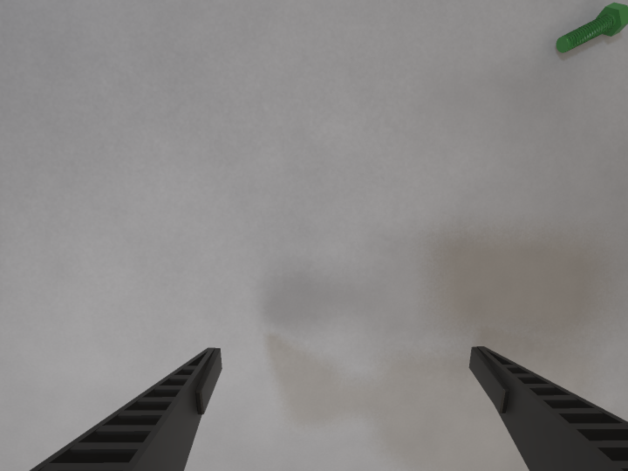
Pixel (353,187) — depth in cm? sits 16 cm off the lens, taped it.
It's 16 centimeters, as stated.
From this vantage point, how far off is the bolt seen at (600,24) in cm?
14.5 centimeters from the camera.
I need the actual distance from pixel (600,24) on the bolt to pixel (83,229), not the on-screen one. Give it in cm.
It comes to 23.2 centimeters.
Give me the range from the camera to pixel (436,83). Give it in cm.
That's 15.2 centimeters.
